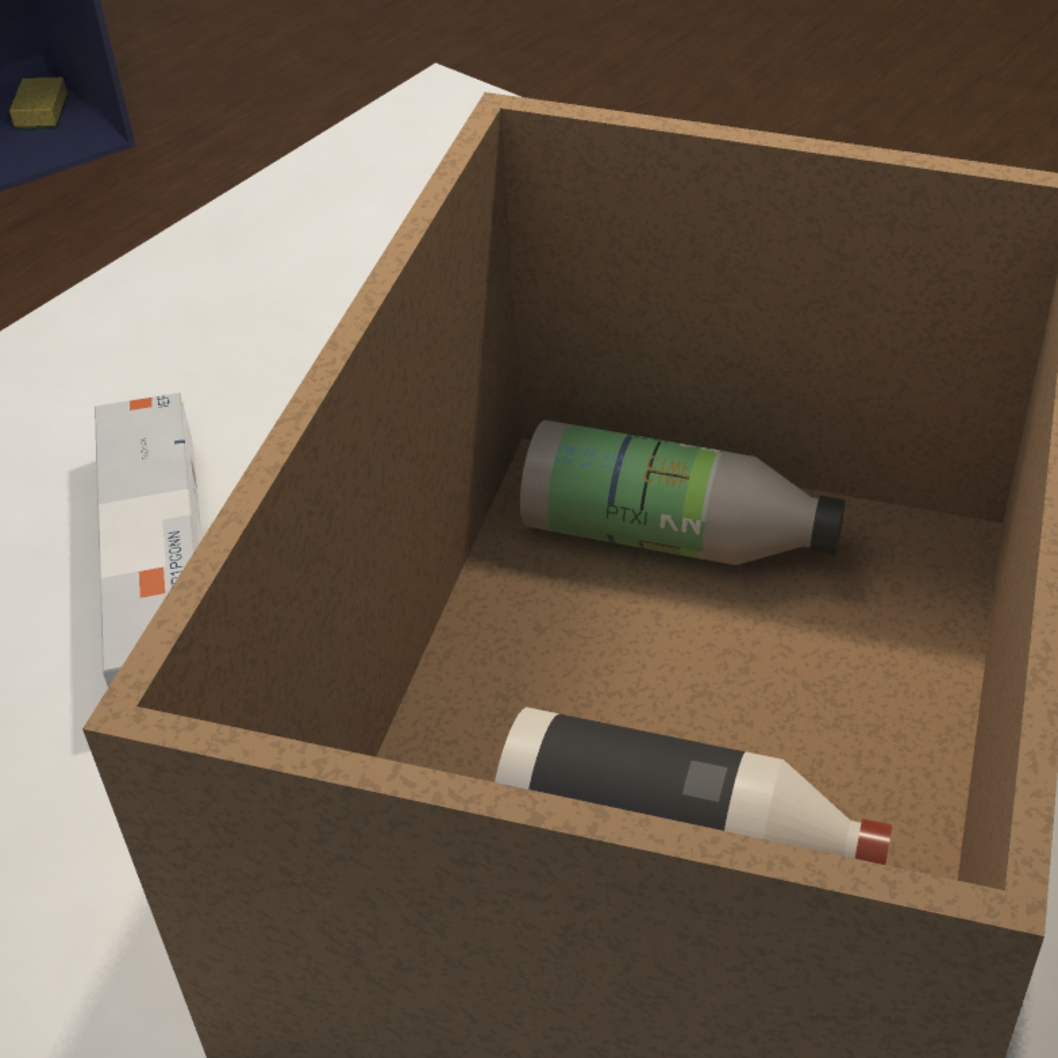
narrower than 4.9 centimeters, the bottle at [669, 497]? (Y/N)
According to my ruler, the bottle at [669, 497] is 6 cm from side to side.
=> N
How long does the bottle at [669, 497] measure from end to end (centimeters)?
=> 17.6 centimeters
